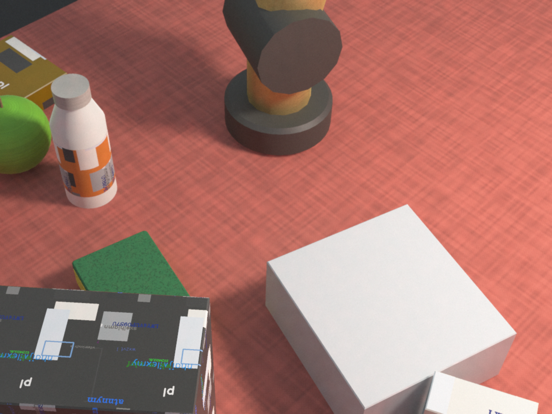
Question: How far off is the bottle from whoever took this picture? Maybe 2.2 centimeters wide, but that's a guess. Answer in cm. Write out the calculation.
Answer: Physical size: about 4.5 cm
Opposite edges: (54, 145), (108, 136)
Size in pixels = sqrt((108 - 54)^2 + (145 - 136)^2) = 55 px
Focal length: about 830 px
Depth = focal length * physical size / size in pixels = 830 * 4.5 / 55 = 67.9 cm
